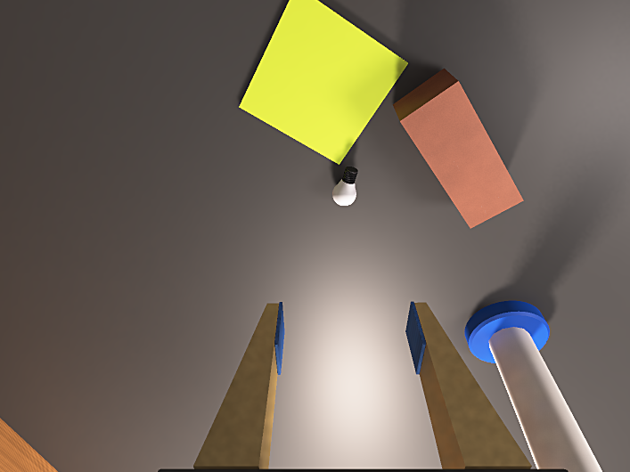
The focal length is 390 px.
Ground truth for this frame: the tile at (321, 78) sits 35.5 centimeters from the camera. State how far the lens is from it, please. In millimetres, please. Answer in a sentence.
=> The camera is 355 mm from the tile at (321, 78).
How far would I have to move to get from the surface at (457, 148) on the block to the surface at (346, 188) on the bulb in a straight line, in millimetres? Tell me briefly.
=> 114 mm
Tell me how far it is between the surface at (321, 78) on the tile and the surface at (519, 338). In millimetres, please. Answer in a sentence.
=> I get 395 mm.
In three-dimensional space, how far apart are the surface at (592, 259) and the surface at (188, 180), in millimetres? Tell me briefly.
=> Straight line: 484 mm.
